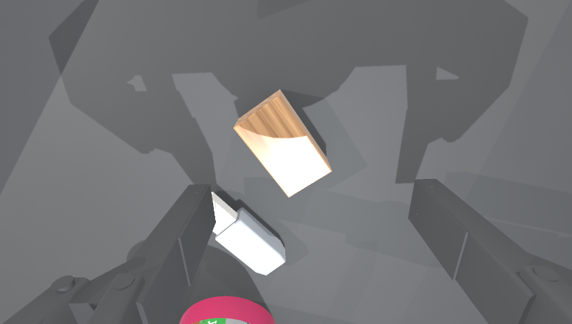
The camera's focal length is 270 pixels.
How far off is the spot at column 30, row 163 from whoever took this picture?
13.3 centimeters

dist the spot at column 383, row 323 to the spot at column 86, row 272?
19.1 centimeters

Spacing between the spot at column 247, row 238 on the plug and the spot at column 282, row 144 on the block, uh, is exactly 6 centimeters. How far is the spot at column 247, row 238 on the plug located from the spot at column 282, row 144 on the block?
6 centimeters

